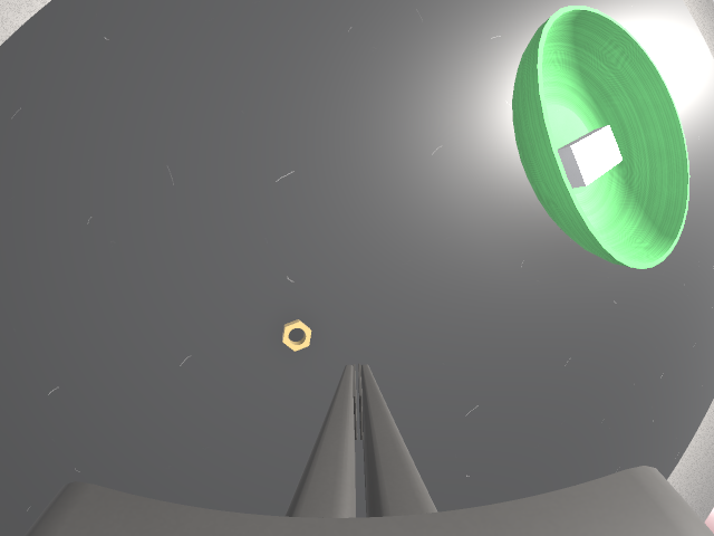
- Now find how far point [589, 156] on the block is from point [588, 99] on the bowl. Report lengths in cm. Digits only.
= 5.7
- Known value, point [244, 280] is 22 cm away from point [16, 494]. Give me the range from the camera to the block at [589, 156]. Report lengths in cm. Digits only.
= 20.1
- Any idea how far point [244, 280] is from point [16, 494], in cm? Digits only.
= 22
